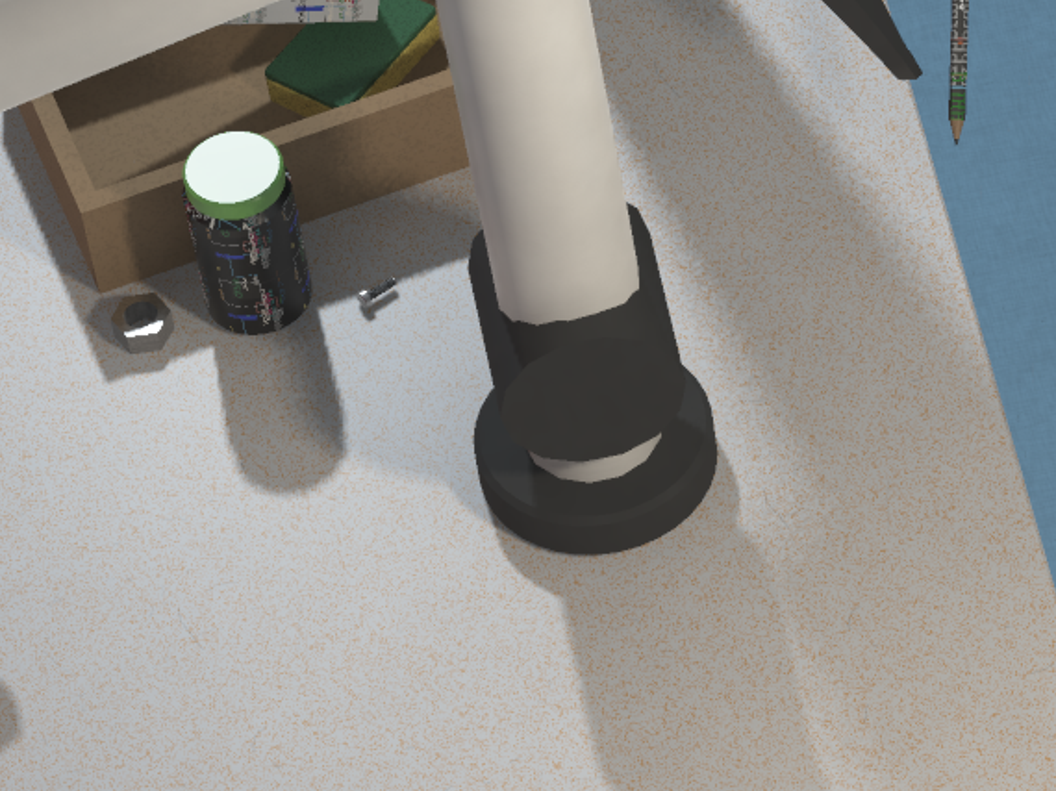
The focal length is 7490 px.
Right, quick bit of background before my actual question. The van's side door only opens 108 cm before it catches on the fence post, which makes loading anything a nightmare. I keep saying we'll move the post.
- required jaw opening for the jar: 6 cm
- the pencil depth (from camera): 430 cm
